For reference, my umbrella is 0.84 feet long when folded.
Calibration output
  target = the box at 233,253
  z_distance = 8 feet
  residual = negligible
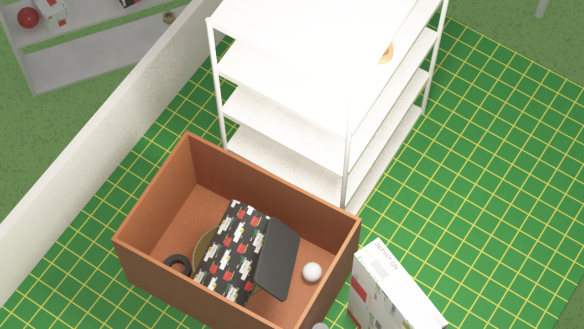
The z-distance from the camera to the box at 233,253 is 8 feet.
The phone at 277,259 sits 7.9 feet from the camera.
